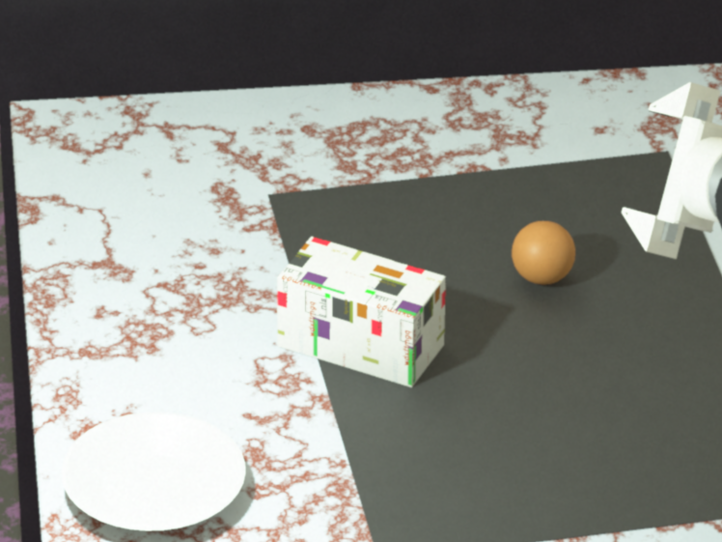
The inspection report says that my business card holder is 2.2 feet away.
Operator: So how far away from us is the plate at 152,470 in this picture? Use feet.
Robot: About 11.9 feet
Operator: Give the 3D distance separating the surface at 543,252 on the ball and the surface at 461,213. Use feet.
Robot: About 0.5 feet
